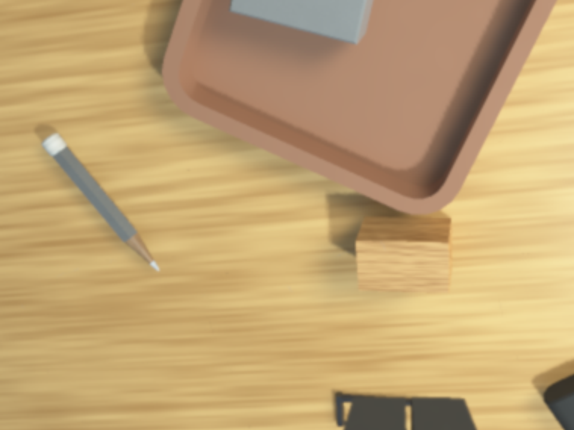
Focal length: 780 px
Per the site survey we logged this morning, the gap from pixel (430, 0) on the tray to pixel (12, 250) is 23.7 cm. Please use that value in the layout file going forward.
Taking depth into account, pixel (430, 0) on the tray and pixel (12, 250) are 23.7 cm apart.
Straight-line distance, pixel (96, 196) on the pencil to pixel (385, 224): 13.2 cm.
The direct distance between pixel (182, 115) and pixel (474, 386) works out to 18.5 cm.
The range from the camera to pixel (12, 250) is 40.2 cm.
